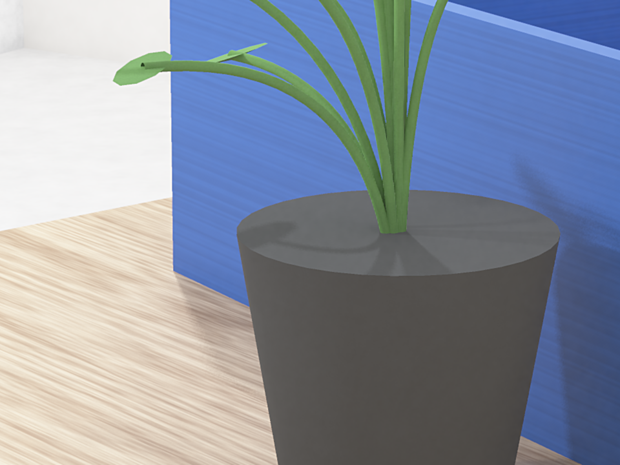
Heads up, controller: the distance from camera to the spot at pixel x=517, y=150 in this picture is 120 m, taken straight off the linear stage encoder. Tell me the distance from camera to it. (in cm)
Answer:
About 120 cm, going by the photo. Is 120 m a typo?
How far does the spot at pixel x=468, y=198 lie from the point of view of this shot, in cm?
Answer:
117 cm
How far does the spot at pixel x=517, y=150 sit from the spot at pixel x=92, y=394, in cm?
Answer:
22 cm
